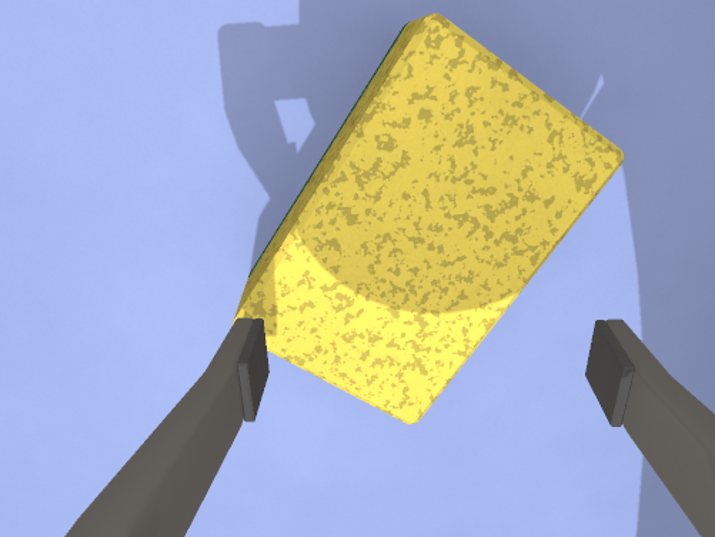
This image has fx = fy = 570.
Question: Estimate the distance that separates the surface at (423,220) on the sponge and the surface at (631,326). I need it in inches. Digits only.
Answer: 4.3

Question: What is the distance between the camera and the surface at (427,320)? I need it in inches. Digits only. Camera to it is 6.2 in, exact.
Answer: 6.2

